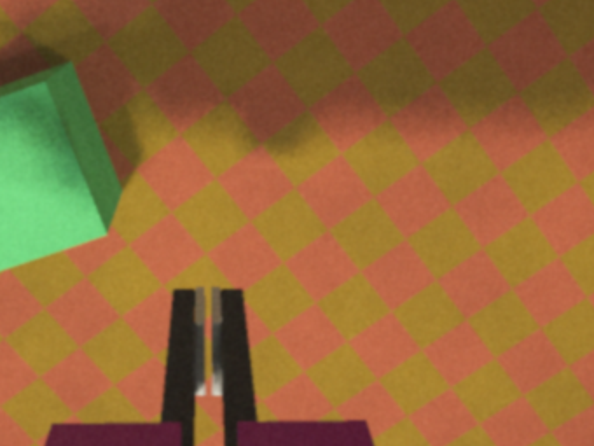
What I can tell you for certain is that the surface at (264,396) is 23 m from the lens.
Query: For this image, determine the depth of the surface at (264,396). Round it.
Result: It looks closer to 23 cm, so I'd double-check that 23 m.
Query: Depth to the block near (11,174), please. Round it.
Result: 17 cm
